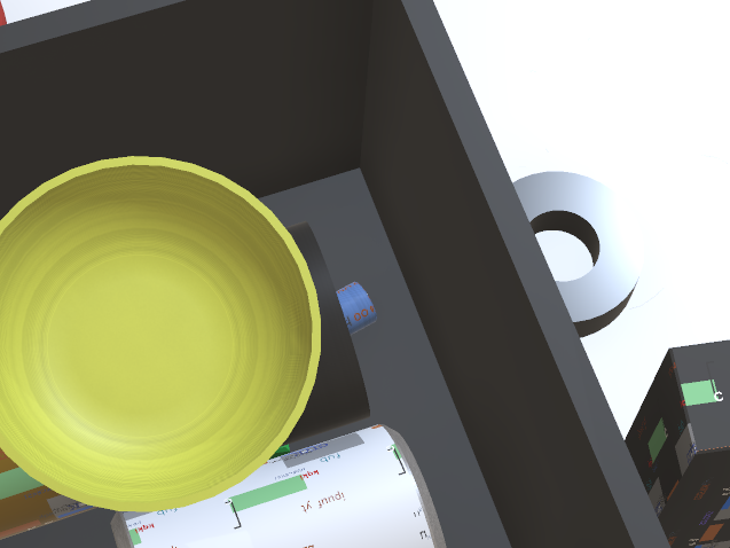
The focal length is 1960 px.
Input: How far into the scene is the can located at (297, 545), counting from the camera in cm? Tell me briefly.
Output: Roughly 68.4 centimetres.
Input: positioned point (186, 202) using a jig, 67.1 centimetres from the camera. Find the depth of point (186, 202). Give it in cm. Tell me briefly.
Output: 67.1 centimetres from the camera.
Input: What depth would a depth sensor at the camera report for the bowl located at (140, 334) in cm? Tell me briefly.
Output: 67.3 centimetres.
